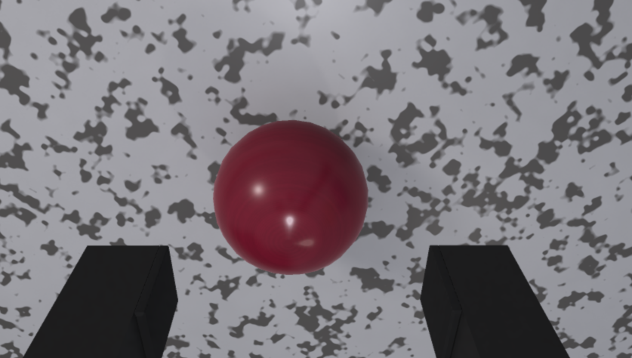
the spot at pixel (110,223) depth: 26.2 cm
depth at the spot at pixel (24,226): 26.3 cm
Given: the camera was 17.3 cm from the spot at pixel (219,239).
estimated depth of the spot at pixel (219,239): 17.3 cm
